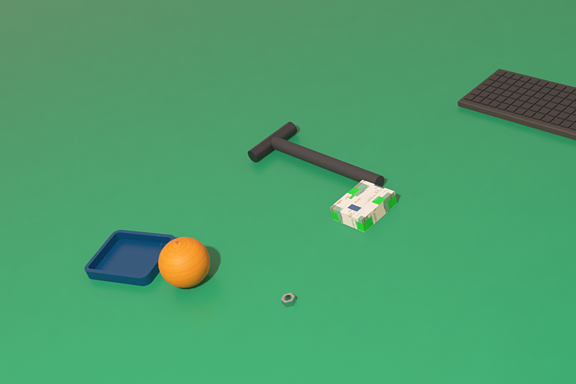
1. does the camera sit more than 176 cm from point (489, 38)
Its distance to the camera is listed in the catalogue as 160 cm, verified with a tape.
Nope
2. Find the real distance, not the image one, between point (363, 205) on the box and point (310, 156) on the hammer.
About 18 cm
